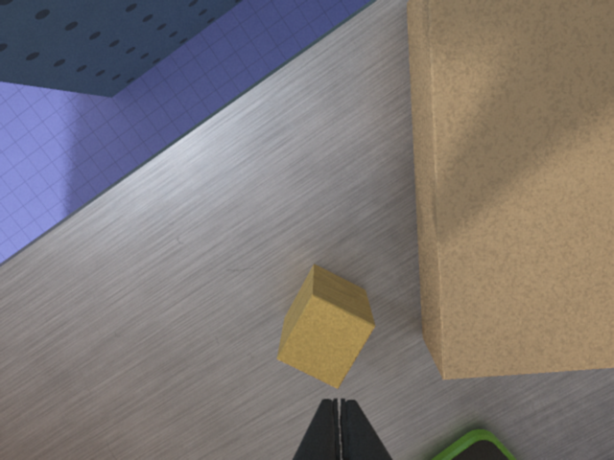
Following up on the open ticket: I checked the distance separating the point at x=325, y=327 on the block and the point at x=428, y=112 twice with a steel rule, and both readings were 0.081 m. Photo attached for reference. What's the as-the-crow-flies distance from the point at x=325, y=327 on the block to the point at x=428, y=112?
0.081 m
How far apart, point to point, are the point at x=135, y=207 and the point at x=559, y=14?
About 0.168 m
